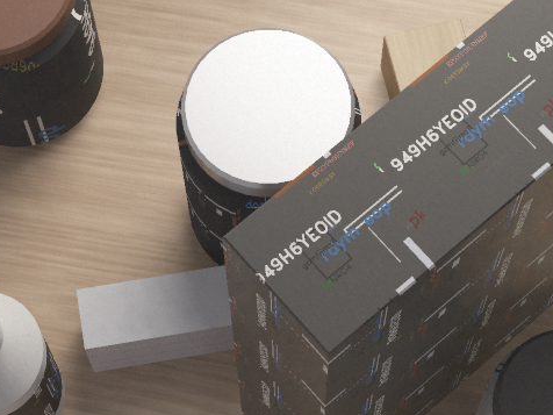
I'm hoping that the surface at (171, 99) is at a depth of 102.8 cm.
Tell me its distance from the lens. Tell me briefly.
Depth: 100.2 cm.

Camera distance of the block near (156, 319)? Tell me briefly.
91.4 cm, roughly.

